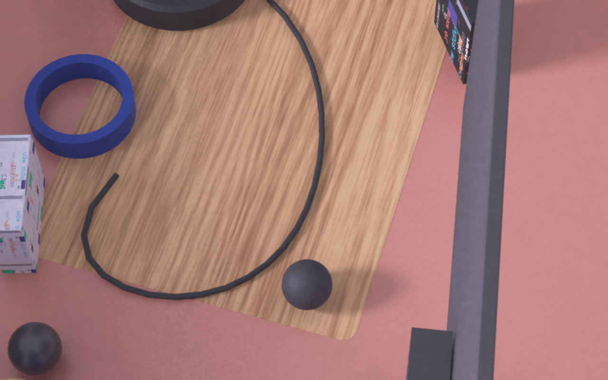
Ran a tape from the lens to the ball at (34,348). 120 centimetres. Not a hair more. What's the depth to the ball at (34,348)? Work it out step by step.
Depth = 120.0 cm (your figure)
No estimate is needed, so the answer is 120.0 cm.
